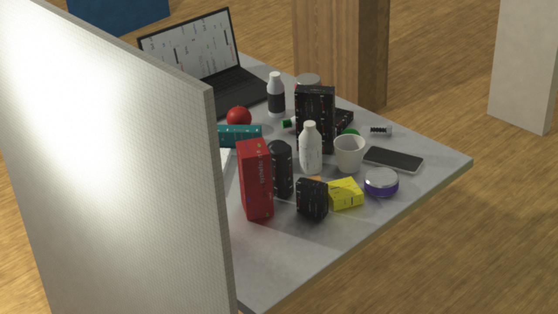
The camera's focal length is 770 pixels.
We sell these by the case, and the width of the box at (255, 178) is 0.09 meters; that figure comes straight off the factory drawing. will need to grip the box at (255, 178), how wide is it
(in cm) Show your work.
Real span = 9.0 cm, as given
So the width is 9.0 cm.
